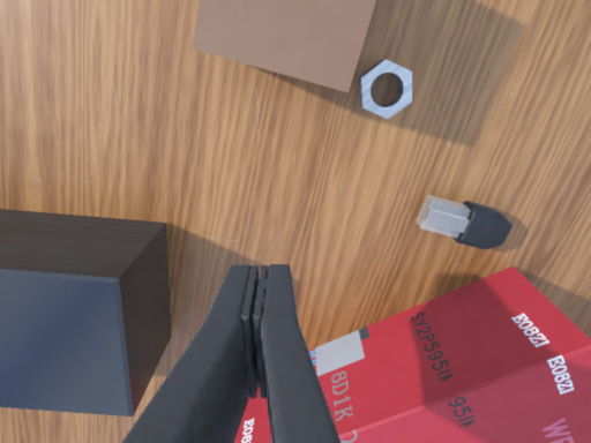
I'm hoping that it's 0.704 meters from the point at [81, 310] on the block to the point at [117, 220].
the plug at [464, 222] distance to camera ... 0.137 meters
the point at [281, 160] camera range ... 0.141 meters
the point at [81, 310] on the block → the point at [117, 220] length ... 0.043 meters
